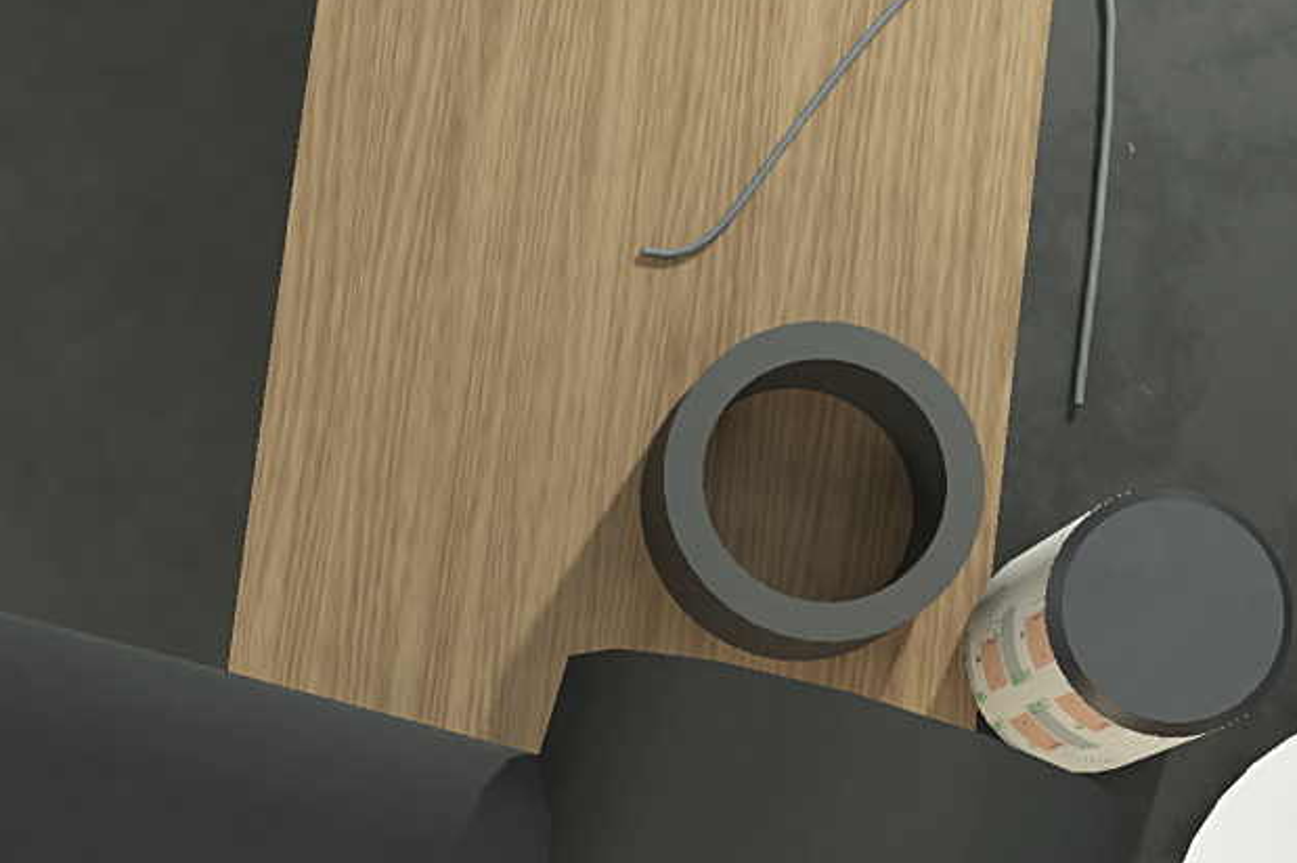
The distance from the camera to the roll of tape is 1.282 metres.
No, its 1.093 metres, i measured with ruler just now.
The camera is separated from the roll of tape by 1.093 metres.
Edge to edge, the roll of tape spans 0.091 metres.
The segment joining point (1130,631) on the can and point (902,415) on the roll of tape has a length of 0.106 metres.
